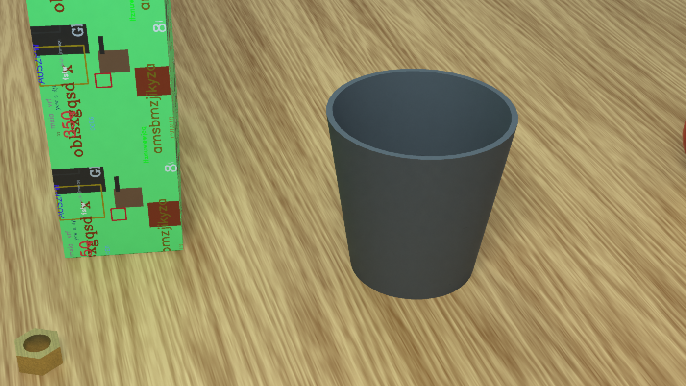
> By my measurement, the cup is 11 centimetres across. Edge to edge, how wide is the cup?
11 centimetres wide.
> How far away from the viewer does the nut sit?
The camera is 65.4 centimetres from the nut.
